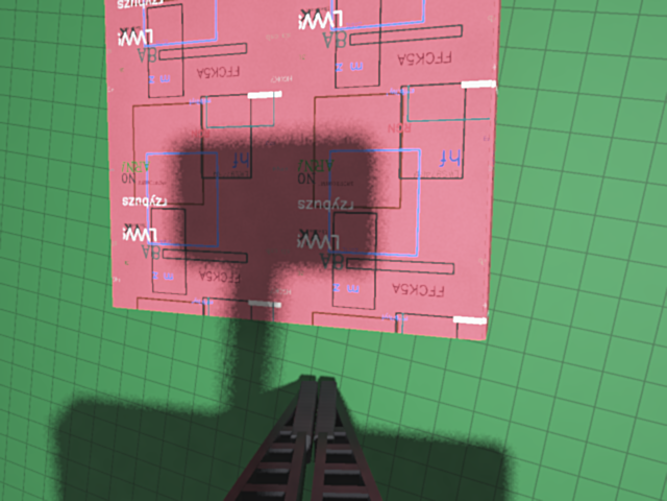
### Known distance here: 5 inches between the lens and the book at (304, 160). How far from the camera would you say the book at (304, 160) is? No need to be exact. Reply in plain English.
Depth: 5 inches.

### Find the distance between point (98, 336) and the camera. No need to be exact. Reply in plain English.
The depth is 7 inches.

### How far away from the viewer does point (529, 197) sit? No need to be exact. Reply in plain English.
Depth: 5 inches.

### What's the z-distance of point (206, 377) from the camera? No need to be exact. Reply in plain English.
6 inches from the camera.

